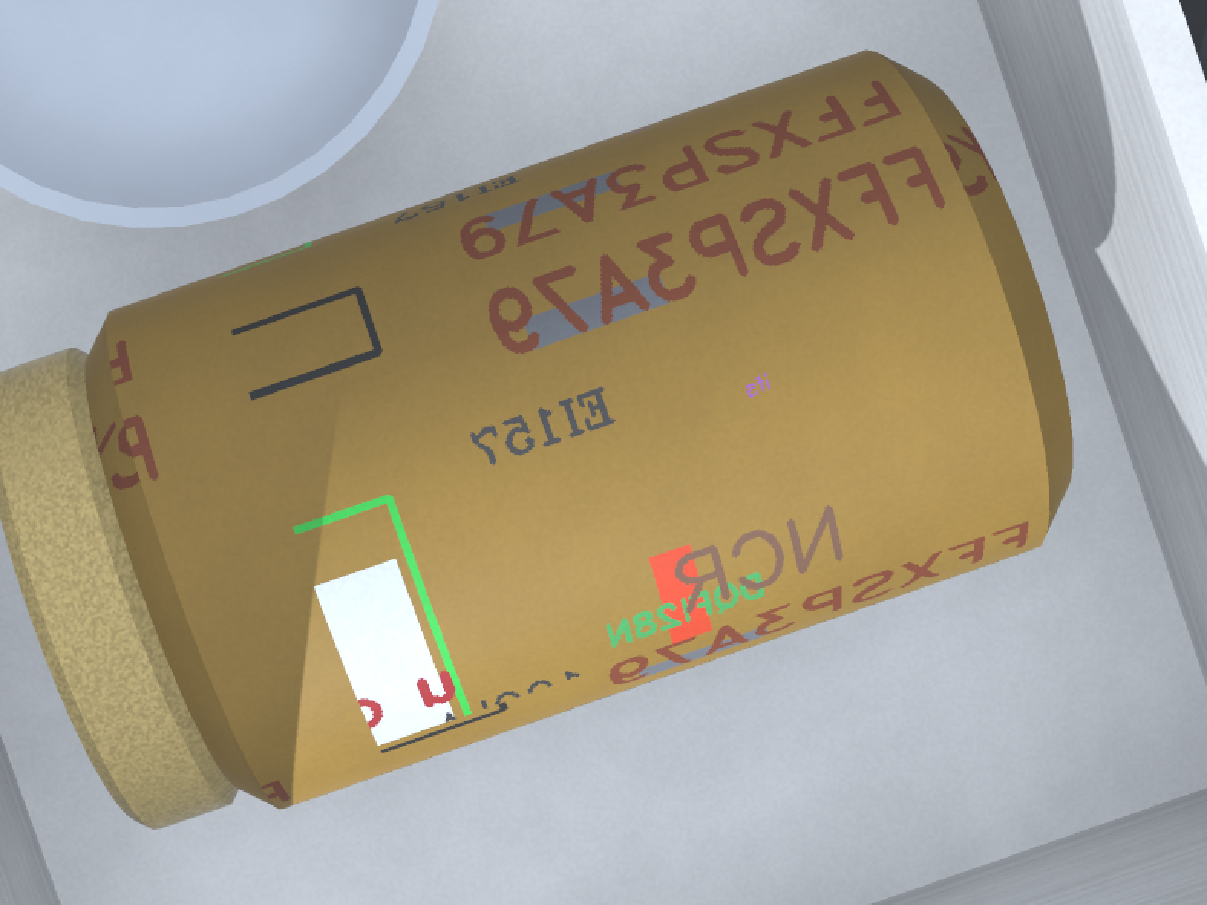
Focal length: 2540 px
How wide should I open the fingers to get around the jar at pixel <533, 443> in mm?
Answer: Somewhere near 73 millimetres.
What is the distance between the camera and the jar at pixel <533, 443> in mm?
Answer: About 331 millimetres.
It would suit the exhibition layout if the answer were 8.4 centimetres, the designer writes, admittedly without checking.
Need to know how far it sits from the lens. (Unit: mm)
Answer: Roughly 331 millimetres from the viewpoint.
